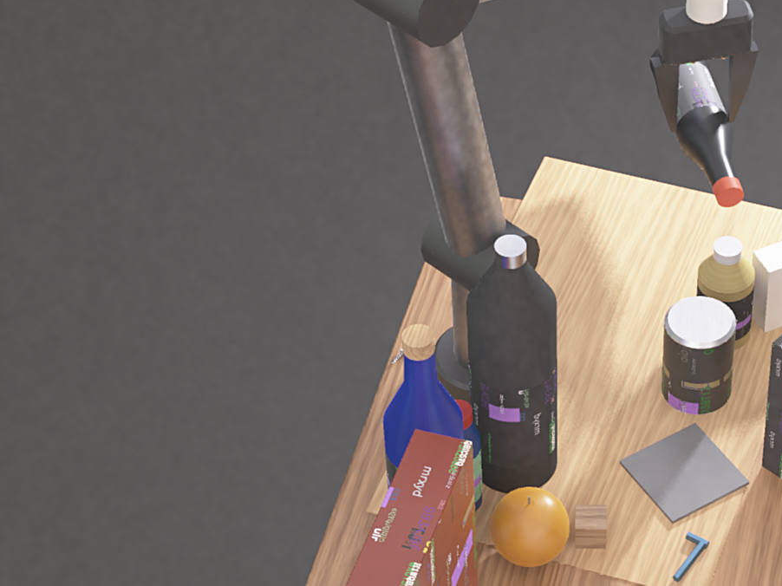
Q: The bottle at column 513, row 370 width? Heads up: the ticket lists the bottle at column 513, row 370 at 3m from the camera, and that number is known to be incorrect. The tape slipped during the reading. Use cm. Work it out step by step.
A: Distance ≈ 242.6 cm
Opposite edges: (468, 364), (557, 364)
Size in the image = 557 − 468 = 89 px
Focal length ≈ 2480 px
Physical size = distance × size in the image ÷ focal length = 242.6 × 89 ÷ 2480 = 8.7 cm
